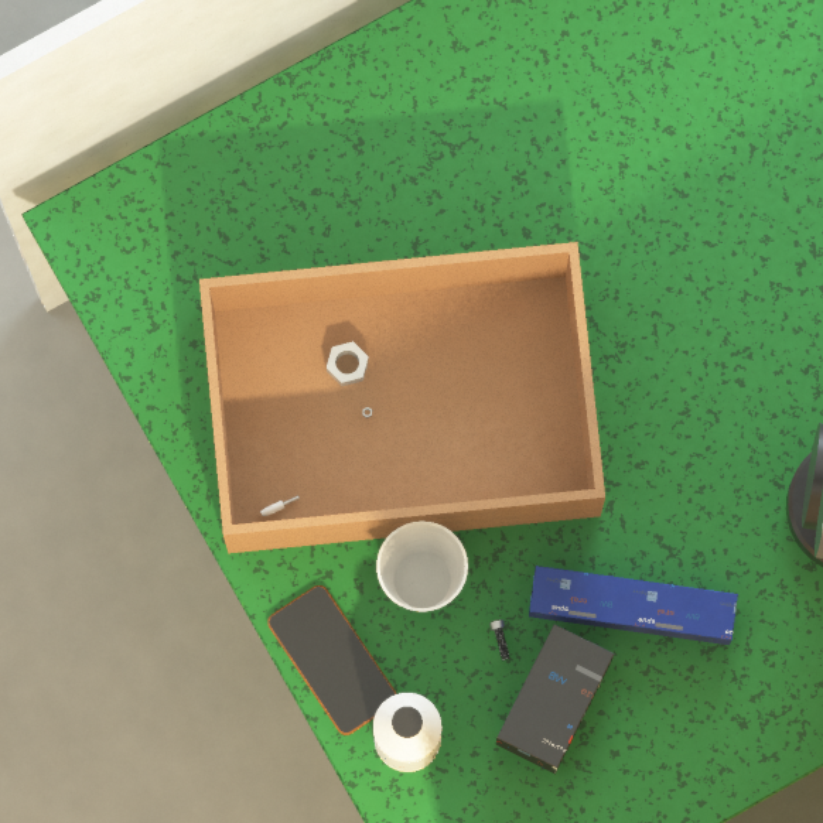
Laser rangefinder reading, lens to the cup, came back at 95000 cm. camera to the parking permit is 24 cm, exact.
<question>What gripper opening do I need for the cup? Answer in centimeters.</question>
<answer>9 cm.</answer>
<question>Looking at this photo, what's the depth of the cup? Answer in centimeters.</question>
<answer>About 443 cm, going by the photo. Is 95000 cm a typo?</answer>
